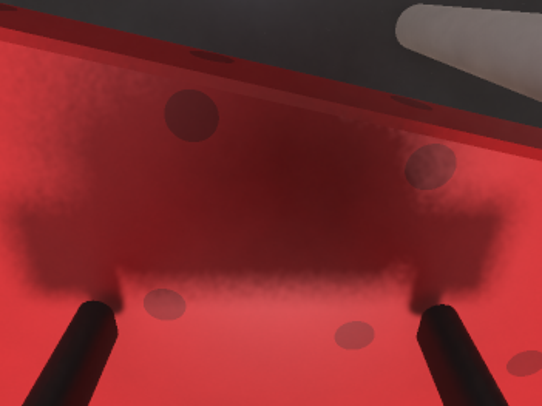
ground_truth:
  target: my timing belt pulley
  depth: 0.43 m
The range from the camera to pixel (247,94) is 0.073 m.
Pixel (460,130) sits 0.079 m from the camera.
